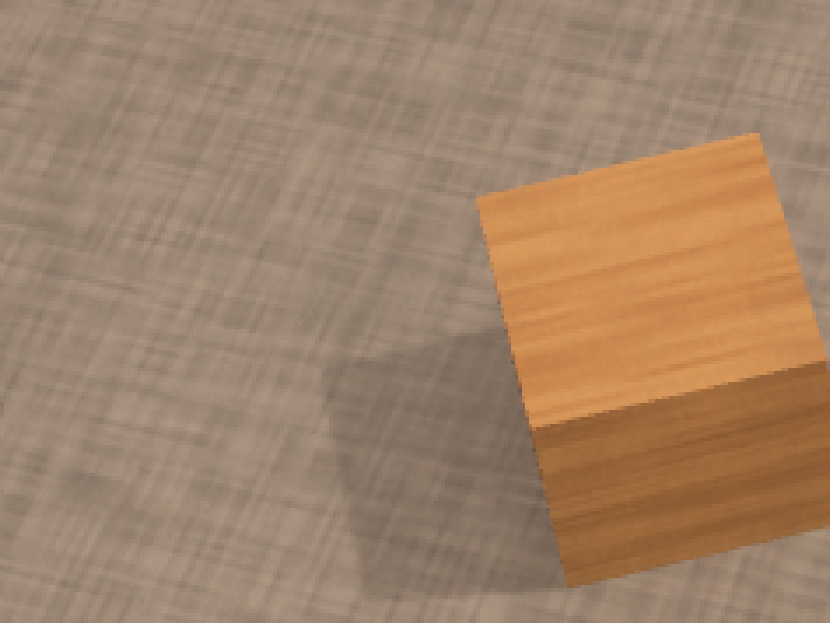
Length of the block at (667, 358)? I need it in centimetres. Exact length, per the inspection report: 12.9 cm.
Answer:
12.9 cm.
